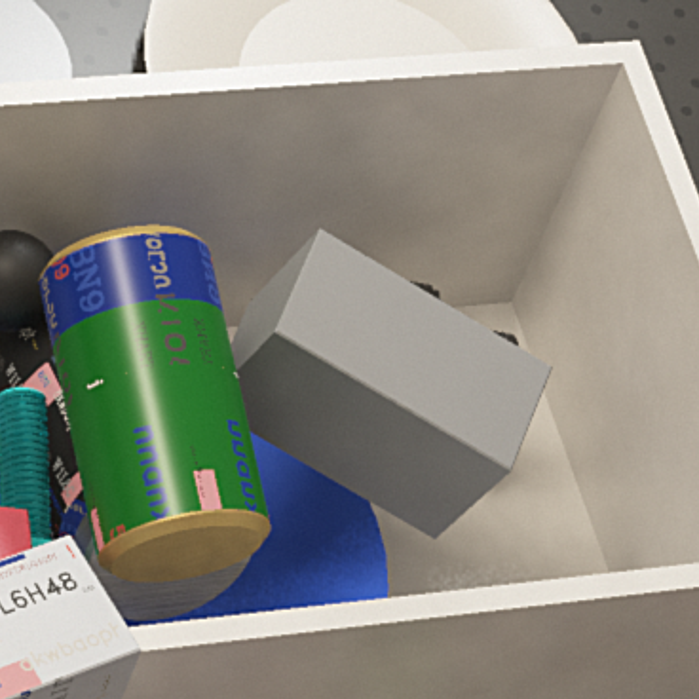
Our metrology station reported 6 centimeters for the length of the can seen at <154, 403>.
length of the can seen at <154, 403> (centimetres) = 6
